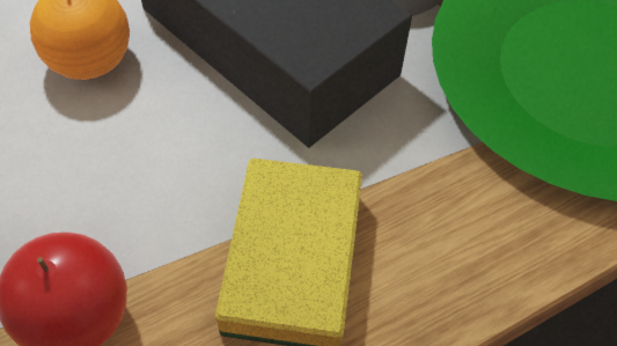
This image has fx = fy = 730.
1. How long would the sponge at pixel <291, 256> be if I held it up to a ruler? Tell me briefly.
That's around 101 millimetres.
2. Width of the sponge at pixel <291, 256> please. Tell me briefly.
Something like 63 millimetres.
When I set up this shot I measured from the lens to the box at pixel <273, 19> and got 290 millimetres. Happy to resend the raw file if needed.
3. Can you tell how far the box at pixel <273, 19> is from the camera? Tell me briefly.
290 millimetres.
